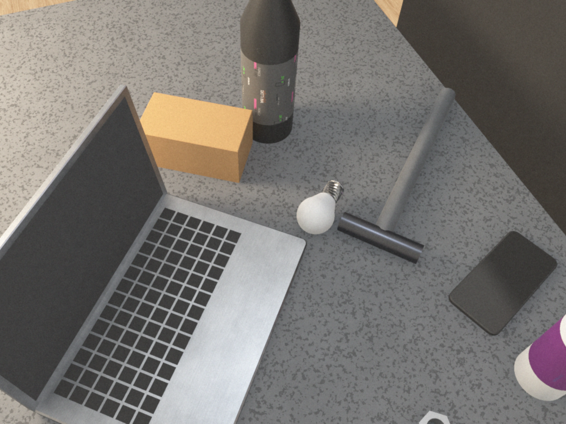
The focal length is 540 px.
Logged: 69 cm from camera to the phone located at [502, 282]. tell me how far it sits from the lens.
69 cm

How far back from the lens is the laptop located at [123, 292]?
65.6 cm

